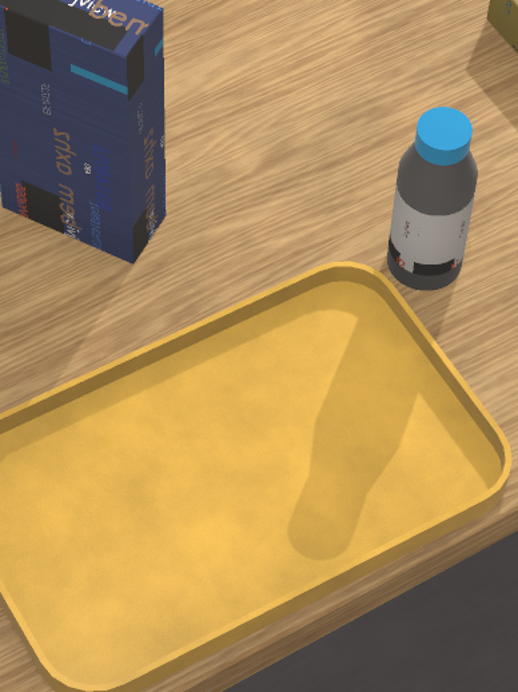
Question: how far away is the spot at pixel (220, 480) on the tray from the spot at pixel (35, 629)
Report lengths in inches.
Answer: 5.2 inches

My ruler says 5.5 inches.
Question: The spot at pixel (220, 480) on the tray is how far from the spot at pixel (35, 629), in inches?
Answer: 5.5 inches

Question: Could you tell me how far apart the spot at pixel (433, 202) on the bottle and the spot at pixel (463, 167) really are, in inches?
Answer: 1.1 inches

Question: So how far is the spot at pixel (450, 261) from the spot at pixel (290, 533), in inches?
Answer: 7.9 inches

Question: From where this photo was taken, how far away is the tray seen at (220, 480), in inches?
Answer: 49.5 inches

